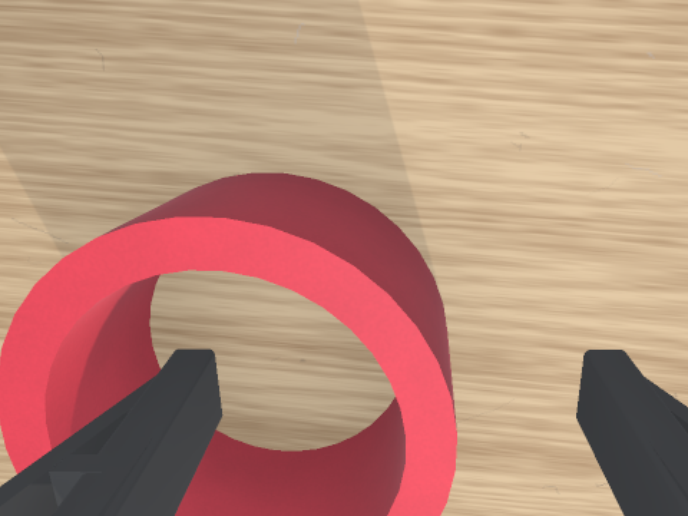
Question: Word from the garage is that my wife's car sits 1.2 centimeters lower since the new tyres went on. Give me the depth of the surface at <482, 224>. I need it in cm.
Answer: 14.7 centimeters

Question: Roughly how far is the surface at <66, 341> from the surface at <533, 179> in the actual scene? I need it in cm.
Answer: 11.3 centimeters

